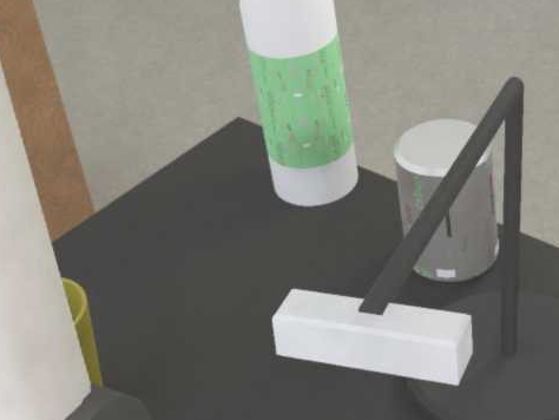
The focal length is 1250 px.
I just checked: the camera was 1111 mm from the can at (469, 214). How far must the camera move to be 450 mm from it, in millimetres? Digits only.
661
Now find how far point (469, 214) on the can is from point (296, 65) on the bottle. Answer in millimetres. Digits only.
223
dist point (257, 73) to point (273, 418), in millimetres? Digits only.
347
